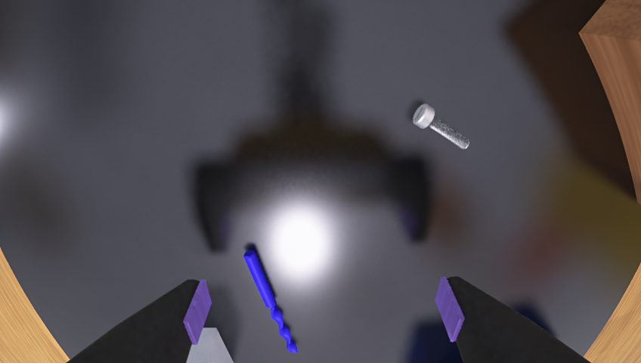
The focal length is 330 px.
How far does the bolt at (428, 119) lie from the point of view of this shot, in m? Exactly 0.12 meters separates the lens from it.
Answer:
No need to estimate: it's 0.12 m.
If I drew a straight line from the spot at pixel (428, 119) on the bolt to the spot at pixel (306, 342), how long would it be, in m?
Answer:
0.148 m
